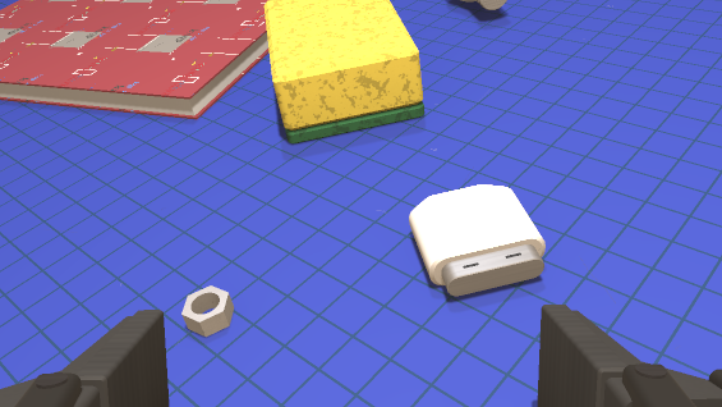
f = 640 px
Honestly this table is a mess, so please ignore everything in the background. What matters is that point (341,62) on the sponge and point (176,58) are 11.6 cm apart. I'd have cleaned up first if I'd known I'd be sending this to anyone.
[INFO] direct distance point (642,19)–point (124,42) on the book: 27 cm
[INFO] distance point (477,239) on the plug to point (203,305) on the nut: 8.5 cm
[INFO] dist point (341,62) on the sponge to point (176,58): 11.6 cm
